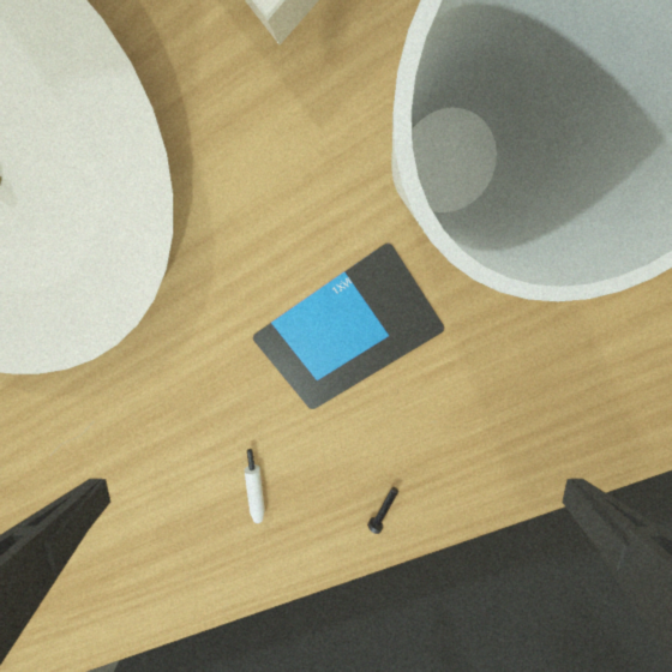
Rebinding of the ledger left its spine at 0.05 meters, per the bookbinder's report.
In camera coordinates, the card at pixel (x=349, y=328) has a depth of 0.19 meters.
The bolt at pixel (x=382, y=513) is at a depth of 0.23 meters.
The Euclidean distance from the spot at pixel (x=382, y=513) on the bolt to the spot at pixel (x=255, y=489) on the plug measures 0.08 meters.
